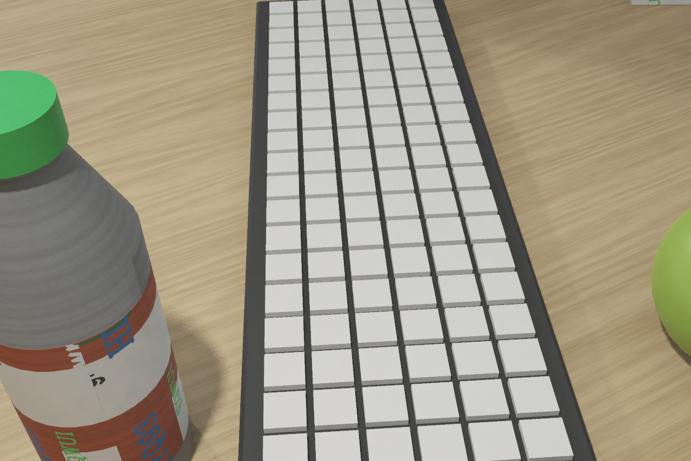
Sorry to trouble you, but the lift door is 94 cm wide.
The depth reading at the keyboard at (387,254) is 37 cm.
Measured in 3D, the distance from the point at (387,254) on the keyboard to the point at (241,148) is 13 cm.
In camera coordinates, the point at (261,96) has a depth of 46 cm.
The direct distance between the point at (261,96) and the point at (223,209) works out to 9 cm.
